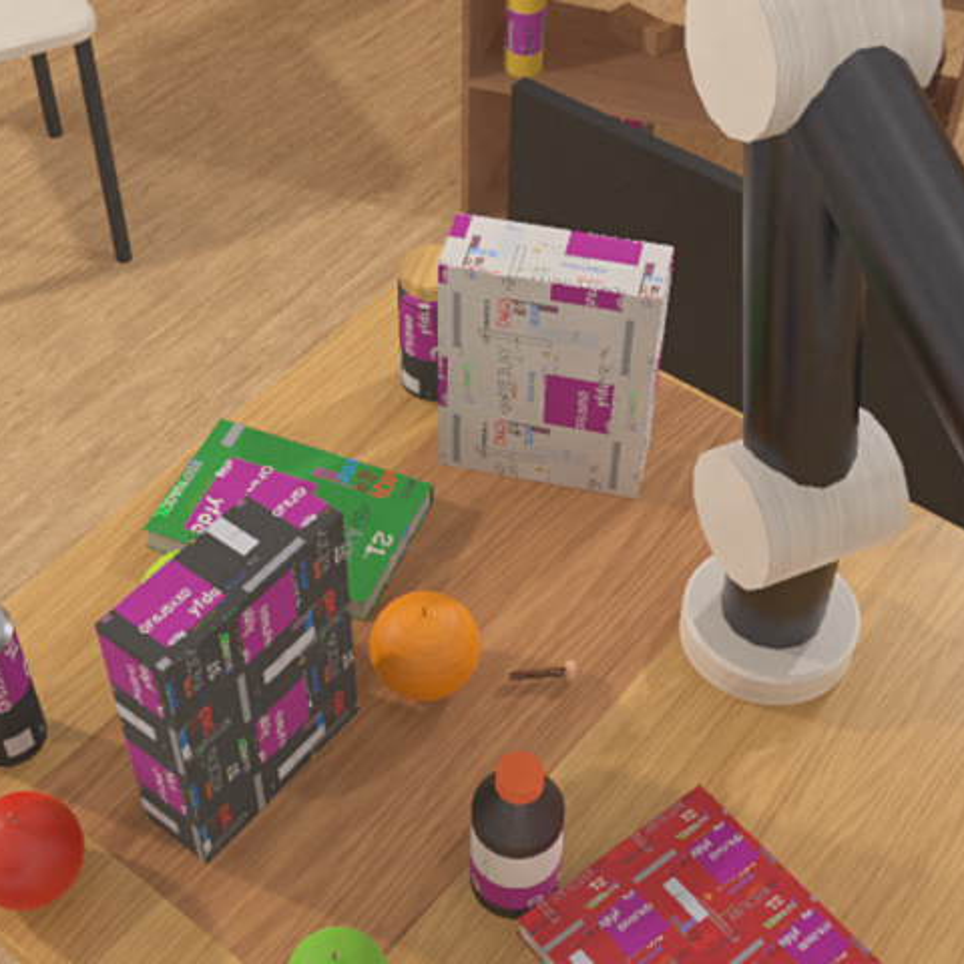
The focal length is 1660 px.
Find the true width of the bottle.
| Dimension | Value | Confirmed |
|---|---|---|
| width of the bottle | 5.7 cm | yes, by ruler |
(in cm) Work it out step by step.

Actual span = 5.7 cm (given)
So the width is 5.7 cm.
